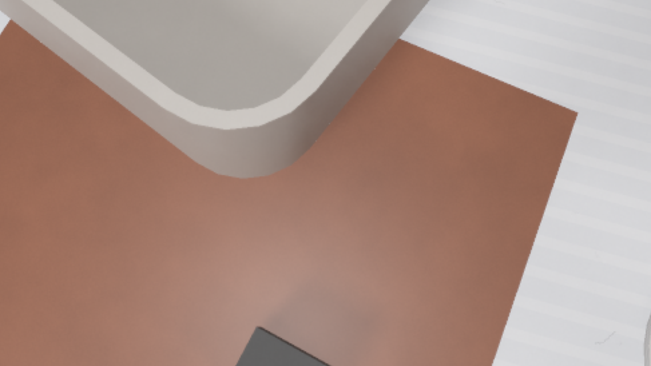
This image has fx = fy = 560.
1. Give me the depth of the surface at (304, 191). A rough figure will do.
In camera coordinates, the surface at (304, 191) has a depth of 26 cm.
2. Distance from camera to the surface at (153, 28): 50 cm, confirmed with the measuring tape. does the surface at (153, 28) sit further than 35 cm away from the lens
Yep
